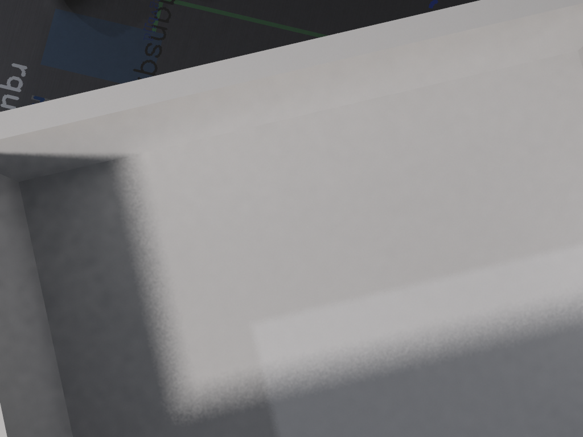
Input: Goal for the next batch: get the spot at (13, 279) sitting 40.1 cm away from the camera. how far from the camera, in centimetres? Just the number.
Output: 28.9
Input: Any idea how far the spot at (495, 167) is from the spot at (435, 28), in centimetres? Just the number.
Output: 8
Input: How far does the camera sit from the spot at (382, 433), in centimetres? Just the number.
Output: 31.4
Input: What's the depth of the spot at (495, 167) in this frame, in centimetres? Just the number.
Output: 32.3
